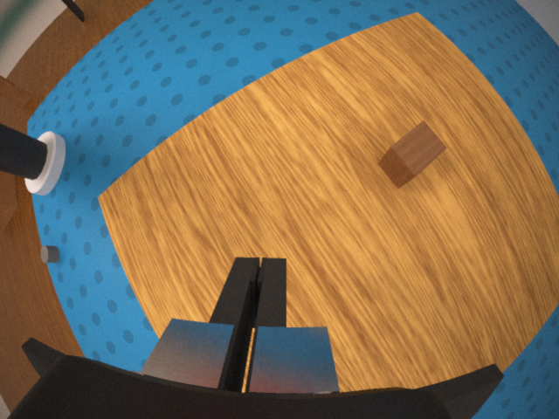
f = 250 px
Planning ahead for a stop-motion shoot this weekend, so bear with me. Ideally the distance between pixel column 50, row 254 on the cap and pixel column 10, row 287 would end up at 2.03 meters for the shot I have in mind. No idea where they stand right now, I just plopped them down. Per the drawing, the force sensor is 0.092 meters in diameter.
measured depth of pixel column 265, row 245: 0.2 meters.
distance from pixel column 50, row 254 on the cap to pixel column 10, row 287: 2.41 meters.
